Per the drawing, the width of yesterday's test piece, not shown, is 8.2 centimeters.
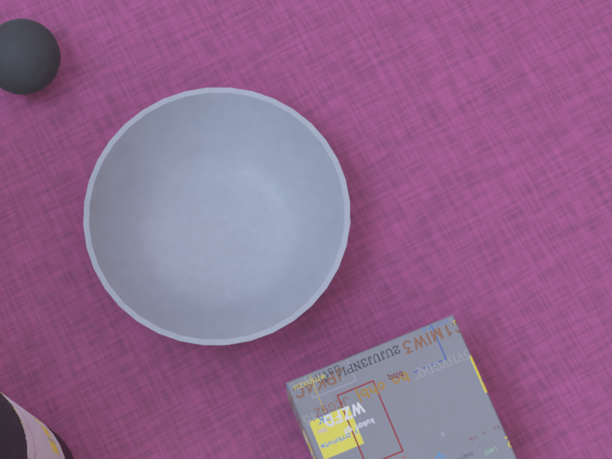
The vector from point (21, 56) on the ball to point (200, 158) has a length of 11.3 centimeters.
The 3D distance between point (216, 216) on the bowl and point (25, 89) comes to 12.8 centimeters.
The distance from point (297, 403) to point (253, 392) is 6.4 centimeters.
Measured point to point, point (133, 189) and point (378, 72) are 15.7 centimeters apart.
